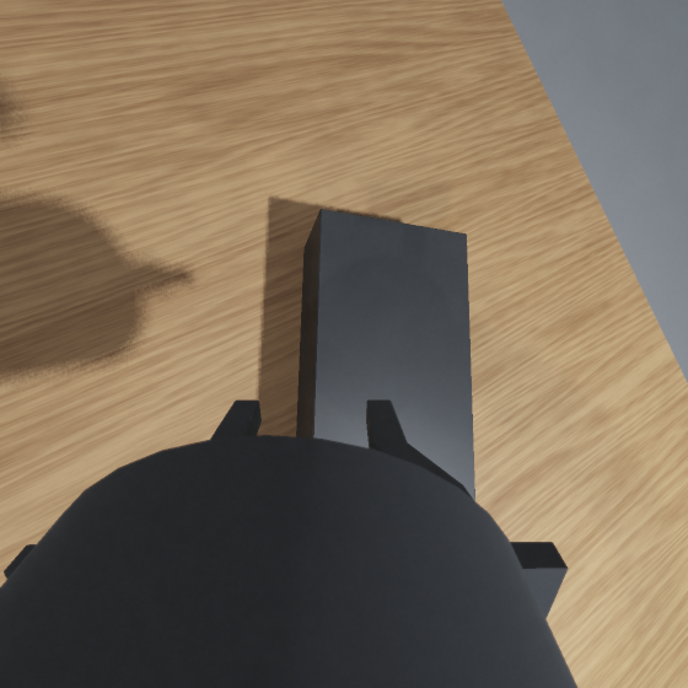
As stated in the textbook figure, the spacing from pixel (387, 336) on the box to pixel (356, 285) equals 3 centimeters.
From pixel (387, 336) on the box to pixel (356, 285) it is 3 centimeters.
